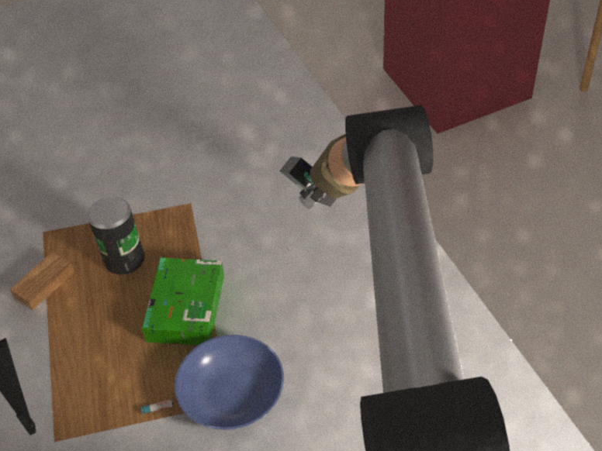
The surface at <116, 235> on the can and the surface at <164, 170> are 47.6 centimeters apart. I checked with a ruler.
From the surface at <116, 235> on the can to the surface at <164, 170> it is 47.6 centimeters.
